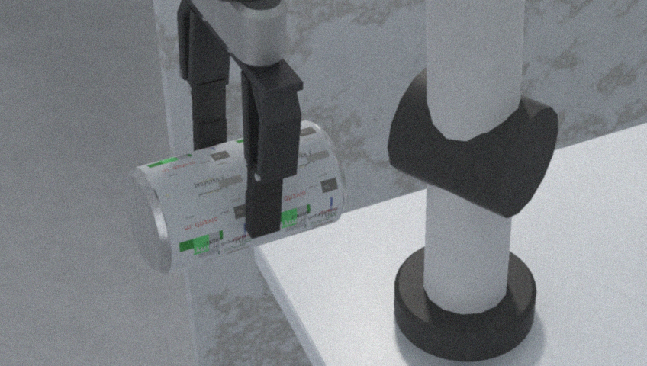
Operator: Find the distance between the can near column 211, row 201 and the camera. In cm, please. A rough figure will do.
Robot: 91 cm
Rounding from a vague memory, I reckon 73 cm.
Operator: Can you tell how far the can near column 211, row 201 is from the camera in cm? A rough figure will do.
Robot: 91 cm
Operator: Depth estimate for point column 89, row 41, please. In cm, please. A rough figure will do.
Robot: 311 cm
